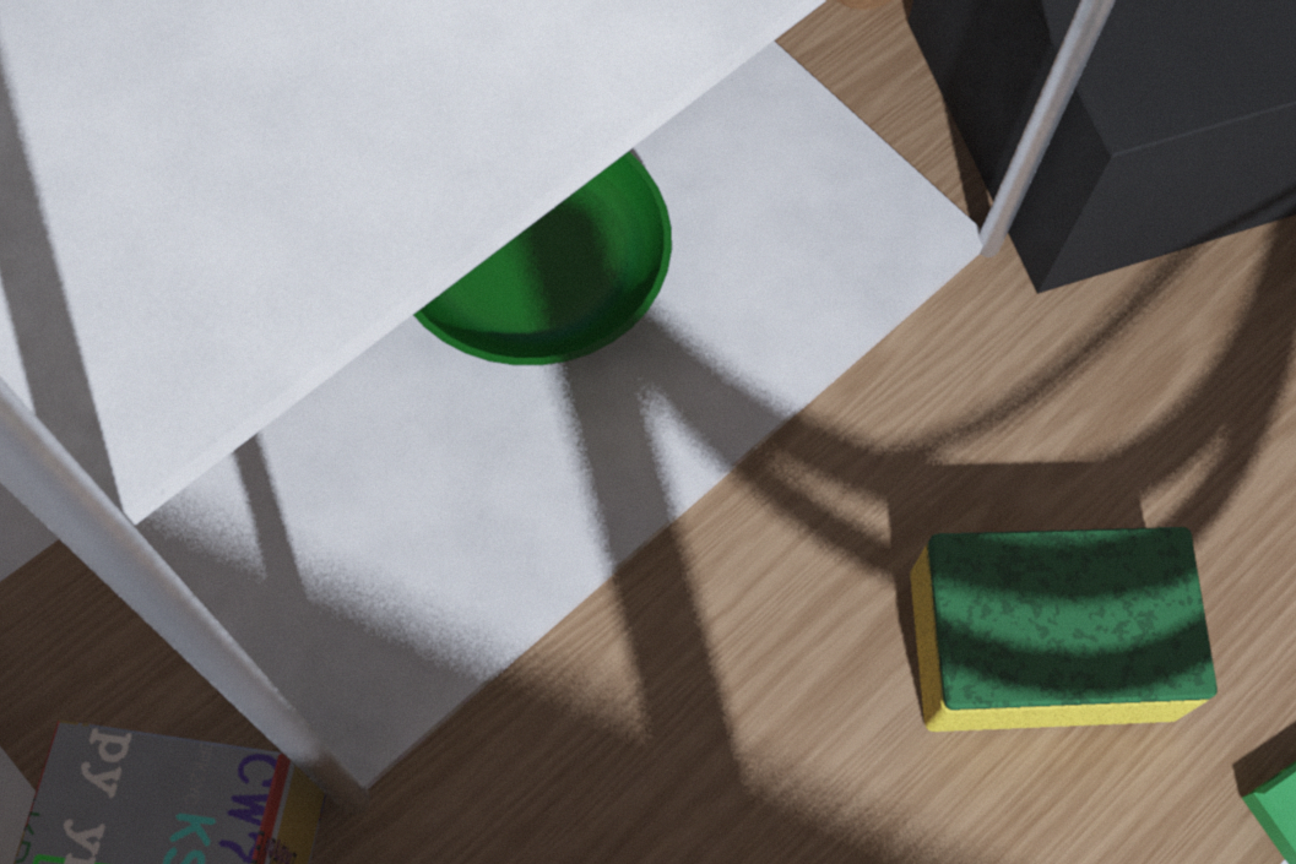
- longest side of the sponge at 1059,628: 0.094 metres.
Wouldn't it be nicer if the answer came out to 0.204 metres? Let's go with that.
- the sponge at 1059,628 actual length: 0.094 metres.
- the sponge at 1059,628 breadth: 0.063 metres.
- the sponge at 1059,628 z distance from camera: 0.501 metres.
